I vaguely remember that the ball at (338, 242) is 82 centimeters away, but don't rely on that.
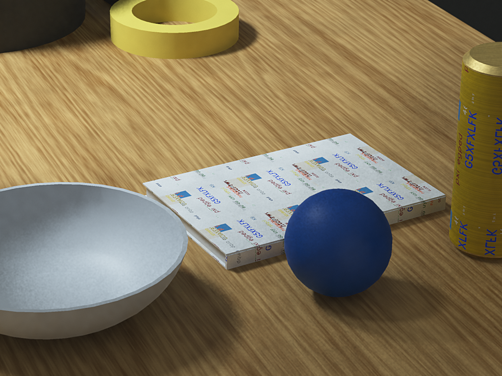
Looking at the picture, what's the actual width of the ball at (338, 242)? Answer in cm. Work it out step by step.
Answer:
Distance ≈ 91.0 cm
Edges: (298, 278), (378, 206)
Size in the image = √((378 − 298)² + (278 − 206)²) = 108 px
Focal length ≈ 1500 px
True size = distance × size in the image ÷ focal length = 91.0 × 108 ÷ 1500 = 6.6 cm
